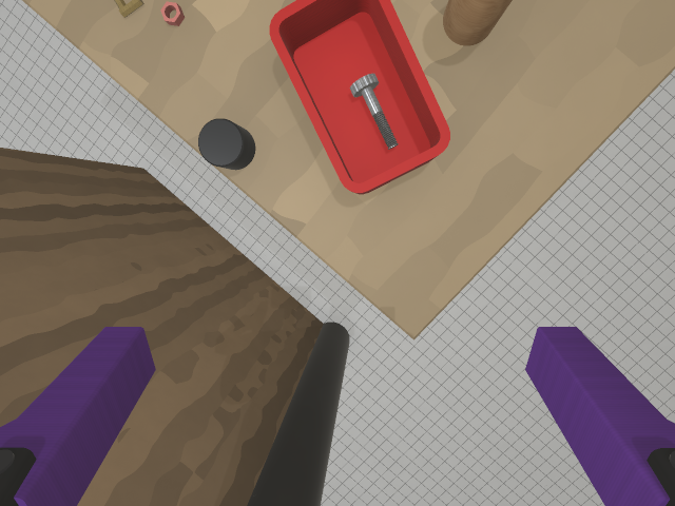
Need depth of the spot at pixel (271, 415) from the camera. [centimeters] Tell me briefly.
Roughly 52.4 cm from the viewpoint.
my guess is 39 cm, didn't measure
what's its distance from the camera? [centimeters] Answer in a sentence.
It's 52.4 cm away.
